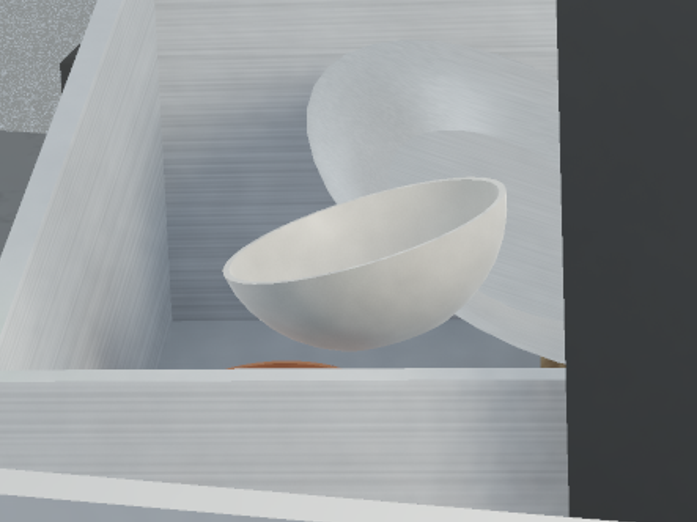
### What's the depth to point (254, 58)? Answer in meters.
2.7 m.

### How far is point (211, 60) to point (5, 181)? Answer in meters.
0.3 m.

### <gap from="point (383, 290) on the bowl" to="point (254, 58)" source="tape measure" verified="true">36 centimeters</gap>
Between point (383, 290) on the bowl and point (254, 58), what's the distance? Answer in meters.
0.36 m.

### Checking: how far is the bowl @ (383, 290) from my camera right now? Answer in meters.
2.32 m.

